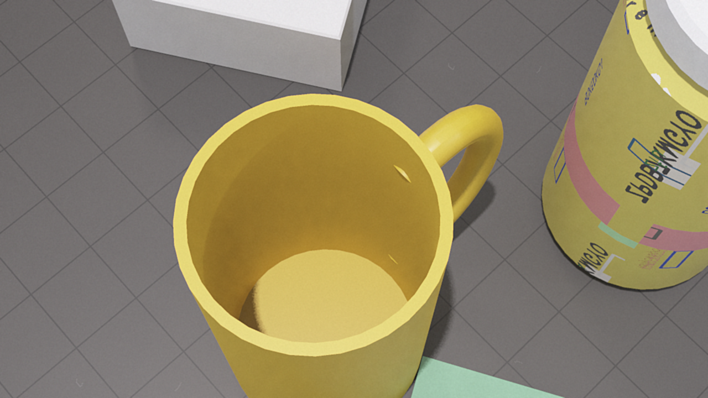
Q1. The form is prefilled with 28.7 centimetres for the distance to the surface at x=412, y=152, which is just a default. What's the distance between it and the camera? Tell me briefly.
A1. The distance from the camera to the surface at x=412, y=152 is 24.5 centimetres.

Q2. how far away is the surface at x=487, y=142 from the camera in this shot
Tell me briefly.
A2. The surface at x=487, y=142 sits 28.4 centimetres from the camera.

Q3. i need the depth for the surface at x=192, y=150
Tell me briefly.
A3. The z-distance from the camera to the surface at x=192, y=150 is 36.8 centimetres.

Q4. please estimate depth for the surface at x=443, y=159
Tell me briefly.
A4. Along the camera's viewing axis, the surface at x=443, y=159 is 26.2 centimetres out.

